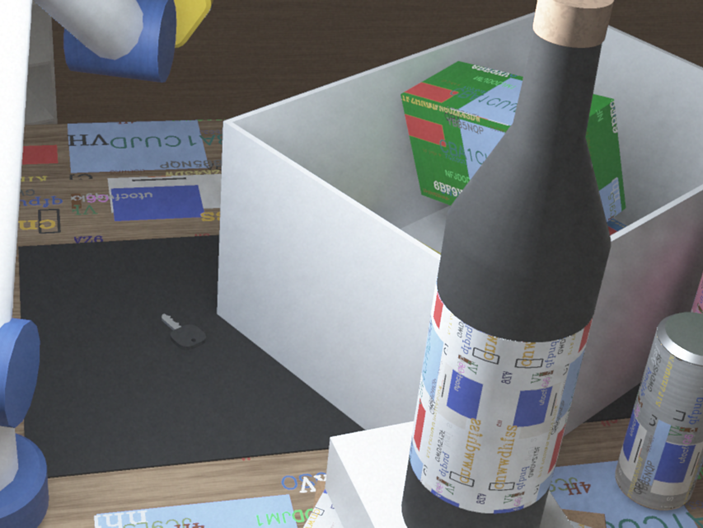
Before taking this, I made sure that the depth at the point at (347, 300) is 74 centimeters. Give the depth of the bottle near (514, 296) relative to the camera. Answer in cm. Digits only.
48.2

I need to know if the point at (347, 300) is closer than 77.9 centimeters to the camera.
yes

